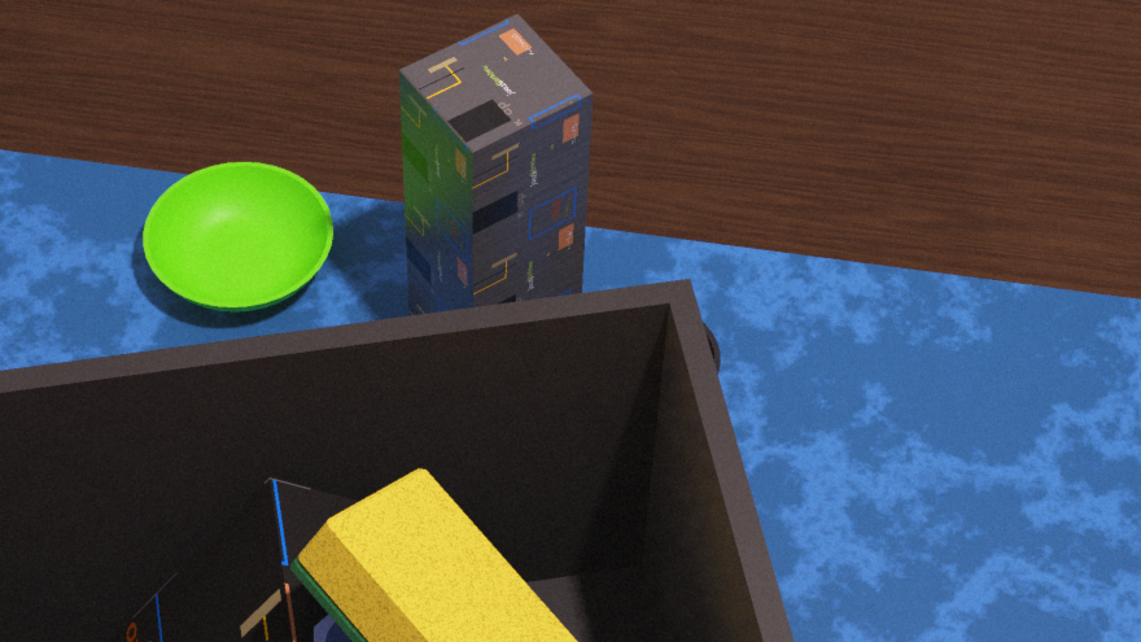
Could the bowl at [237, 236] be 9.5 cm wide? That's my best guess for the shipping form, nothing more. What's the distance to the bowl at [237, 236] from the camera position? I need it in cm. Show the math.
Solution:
True span ≈ 10.6 cm
Edges: (143, 236), (332, 236)
Span in the image = 332 - 143 = 189 px
Focal length ≈ 2320 px
Distance from the camera = focal length · true span / span in the image = 2320 · 10.6 / 189 = 130.1 cm
